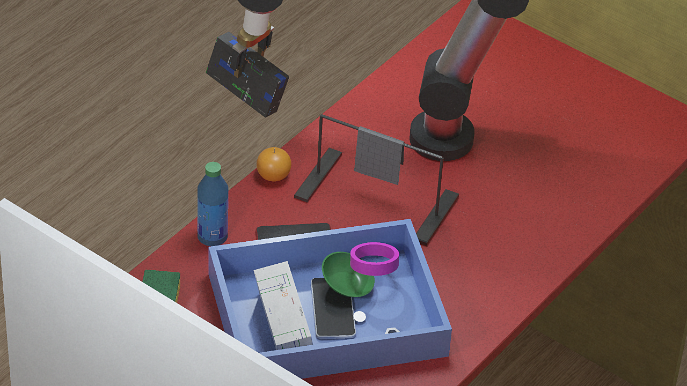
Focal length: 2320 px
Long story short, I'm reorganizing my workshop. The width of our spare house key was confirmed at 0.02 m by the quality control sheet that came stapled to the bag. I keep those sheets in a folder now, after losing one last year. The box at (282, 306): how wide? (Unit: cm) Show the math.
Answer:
Distance ≈ 432.5 cm
Edge pixels: (265, 312), (300, 302)
Size in pixels = √((300 − 265)² + (312 − 302)²) = 36 px
Actual size = distance × size in pixels / focal length = 432.5 × 36 / 2320 = 6.7 cm
